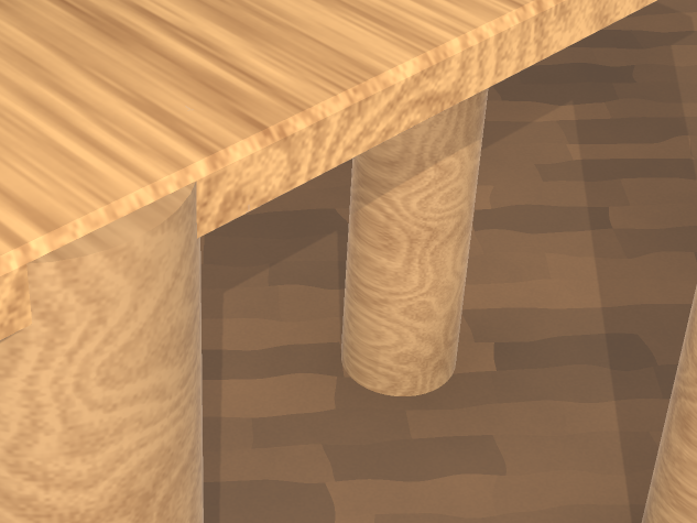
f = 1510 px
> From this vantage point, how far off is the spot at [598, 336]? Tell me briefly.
Maybe 377 mm.
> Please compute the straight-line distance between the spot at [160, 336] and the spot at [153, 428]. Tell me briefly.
10 mm
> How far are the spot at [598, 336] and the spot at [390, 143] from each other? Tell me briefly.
They're about 92 mm apart.
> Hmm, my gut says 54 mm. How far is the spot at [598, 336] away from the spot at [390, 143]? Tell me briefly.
Roughly 92 mm.
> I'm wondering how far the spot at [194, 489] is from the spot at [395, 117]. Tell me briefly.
About 40 mm.
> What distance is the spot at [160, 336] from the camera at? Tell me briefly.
Around 128 mm.
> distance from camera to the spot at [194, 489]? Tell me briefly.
It's roughly 145 mm from the lens.
